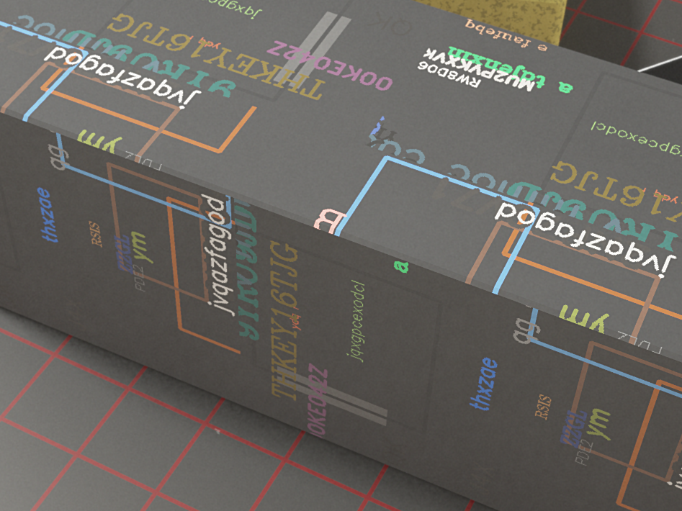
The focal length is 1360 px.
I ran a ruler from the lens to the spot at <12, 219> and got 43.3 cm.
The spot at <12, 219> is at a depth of 43.3 cm.
